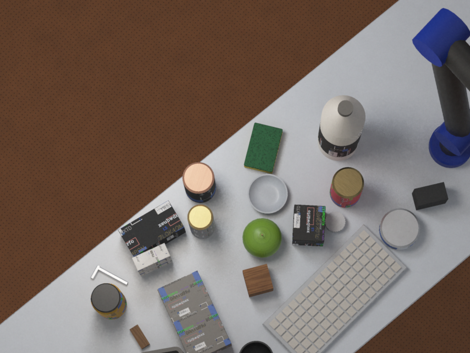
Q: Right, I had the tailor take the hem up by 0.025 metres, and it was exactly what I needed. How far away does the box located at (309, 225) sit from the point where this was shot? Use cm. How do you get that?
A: True span ≈ 6.5 cm
Opposite edges: (293, 224), (324, 226)
Span in pixels = sqrt((324 - 293)^2 + (226 - 224)^2) = 31 px
Focal length ≈ 1570 px
Distance = focal length * true span / span in pixels = 1570 * 6.5 / 31 = 329.2 cm
